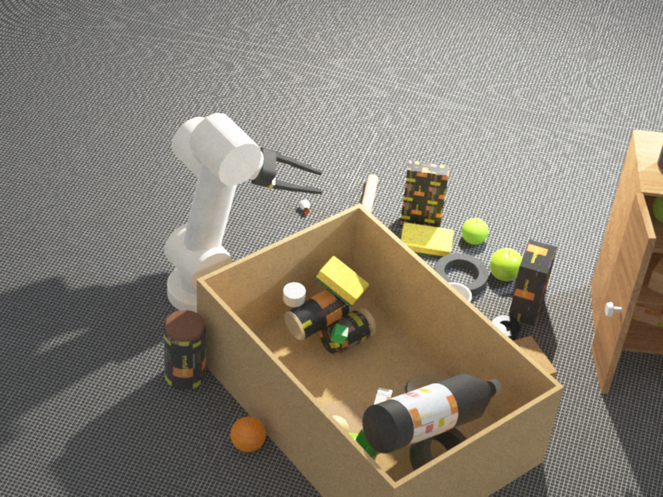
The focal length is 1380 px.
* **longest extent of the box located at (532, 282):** 0.18 metres
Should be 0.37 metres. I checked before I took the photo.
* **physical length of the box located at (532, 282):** 0.37 metres
